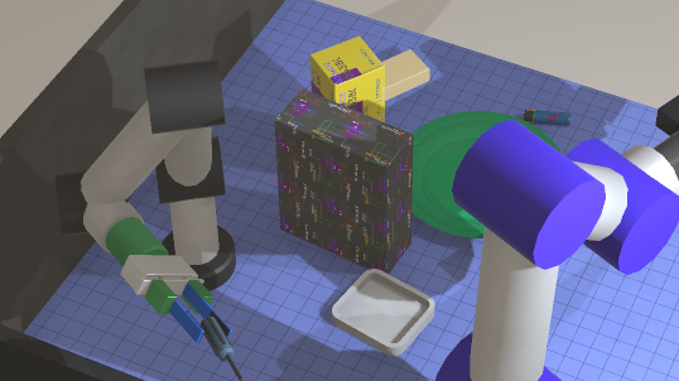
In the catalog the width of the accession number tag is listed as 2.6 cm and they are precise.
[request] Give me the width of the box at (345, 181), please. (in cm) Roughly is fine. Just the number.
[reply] 19
